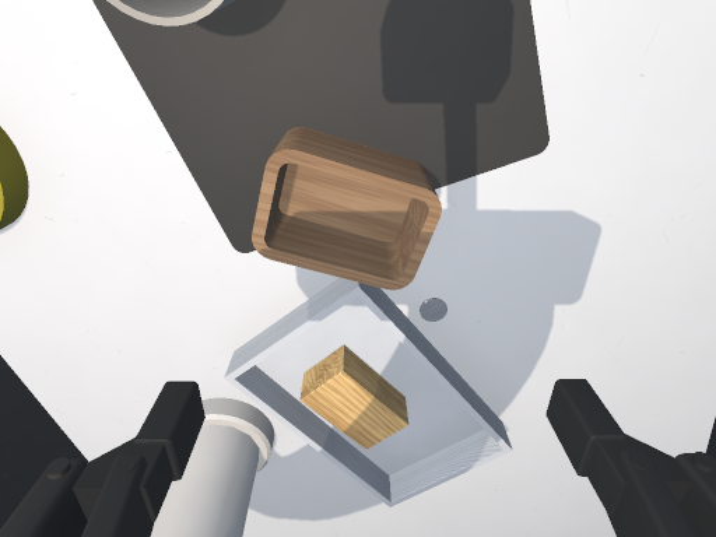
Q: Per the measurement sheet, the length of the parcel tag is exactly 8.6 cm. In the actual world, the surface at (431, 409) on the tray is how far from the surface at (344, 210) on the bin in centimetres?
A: It comes to 21 cm.
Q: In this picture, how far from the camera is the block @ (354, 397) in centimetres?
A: The block @ (354, 397) sits about 34 cm away.
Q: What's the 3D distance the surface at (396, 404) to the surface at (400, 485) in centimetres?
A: About 11.7 cm, straight-line.
